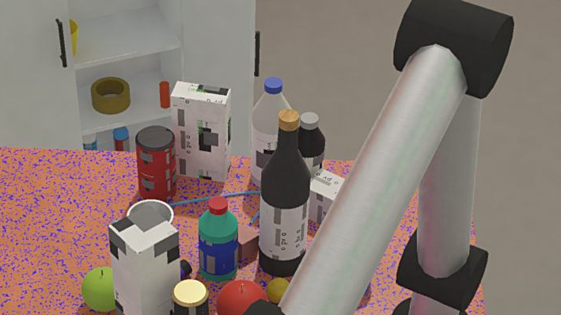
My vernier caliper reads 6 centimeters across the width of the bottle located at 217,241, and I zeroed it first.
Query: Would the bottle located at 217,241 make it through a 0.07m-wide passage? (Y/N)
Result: Y
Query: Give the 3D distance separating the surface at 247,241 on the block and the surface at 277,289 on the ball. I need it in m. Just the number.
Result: 0.11
